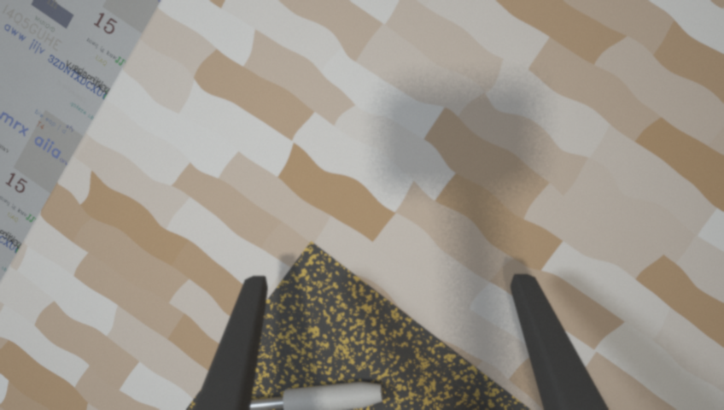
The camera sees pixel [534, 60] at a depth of 162 millimetres.
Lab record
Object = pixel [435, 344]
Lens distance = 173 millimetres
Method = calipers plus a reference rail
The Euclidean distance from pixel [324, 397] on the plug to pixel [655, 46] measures 162 millimetres.
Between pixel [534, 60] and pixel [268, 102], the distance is 92 millimetres.
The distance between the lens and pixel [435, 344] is 173 millimetres.
